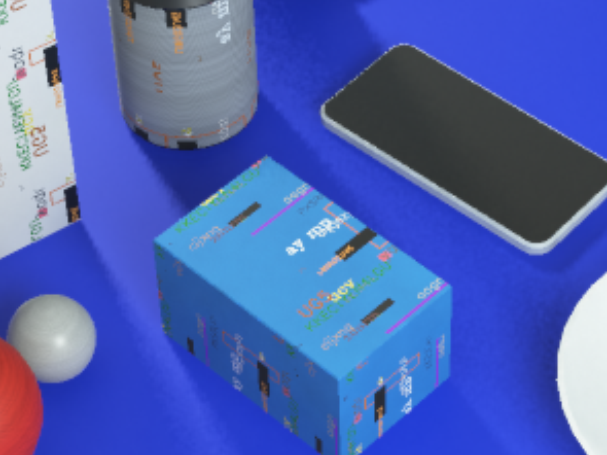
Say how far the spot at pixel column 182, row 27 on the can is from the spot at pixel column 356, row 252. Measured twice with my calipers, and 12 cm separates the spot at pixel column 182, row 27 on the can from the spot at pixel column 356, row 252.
12 cm
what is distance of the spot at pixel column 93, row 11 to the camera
104.8 cm
